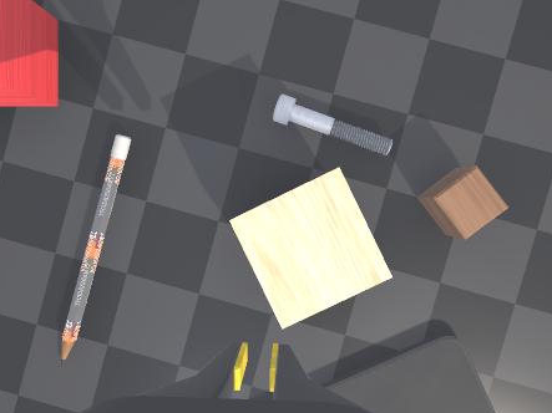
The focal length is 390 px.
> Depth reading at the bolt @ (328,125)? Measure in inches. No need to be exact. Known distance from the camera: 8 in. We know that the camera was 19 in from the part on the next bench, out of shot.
8 in.
